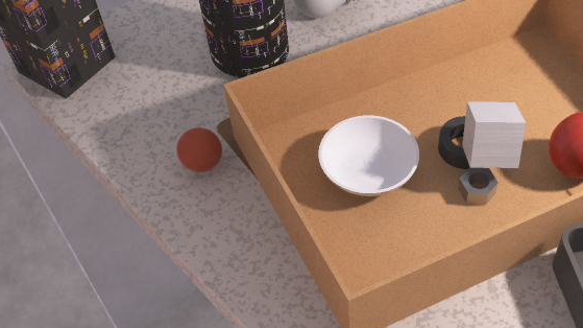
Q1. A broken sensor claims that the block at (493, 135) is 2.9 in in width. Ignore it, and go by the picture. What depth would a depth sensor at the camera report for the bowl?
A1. approximately 30.9 in

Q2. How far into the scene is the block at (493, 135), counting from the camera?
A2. approximately 28.3 in

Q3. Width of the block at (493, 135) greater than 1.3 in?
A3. yes

